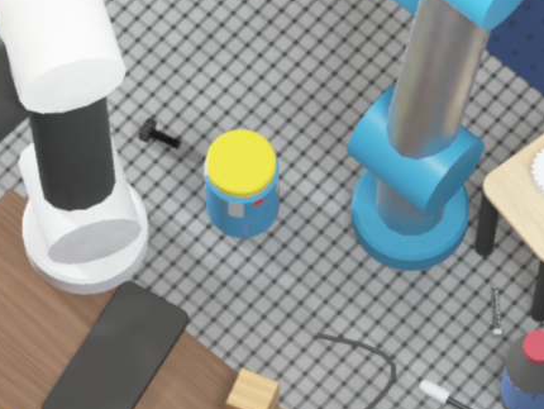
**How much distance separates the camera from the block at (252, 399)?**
2.99 m

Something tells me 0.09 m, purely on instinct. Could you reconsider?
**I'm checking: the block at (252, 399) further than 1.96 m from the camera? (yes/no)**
yes

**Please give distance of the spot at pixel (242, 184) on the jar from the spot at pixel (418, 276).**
0.21 m

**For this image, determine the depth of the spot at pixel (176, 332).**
3.05 m

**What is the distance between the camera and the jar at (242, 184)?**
3 m

